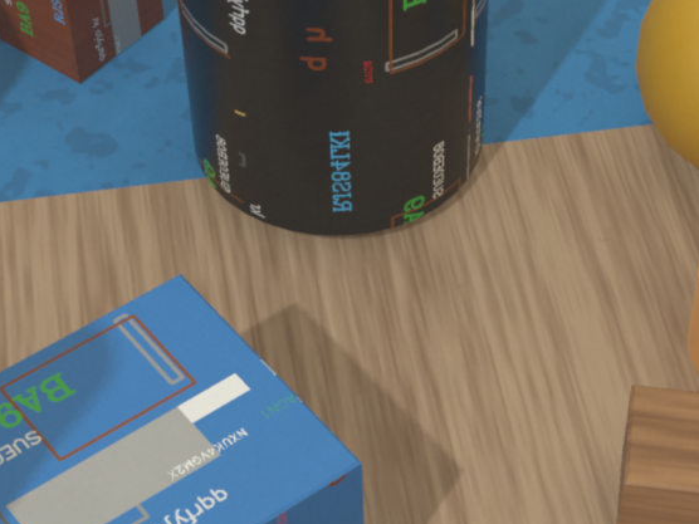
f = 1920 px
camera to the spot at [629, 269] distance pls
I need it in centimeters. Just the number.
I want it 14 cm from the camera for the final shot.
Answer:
56.4
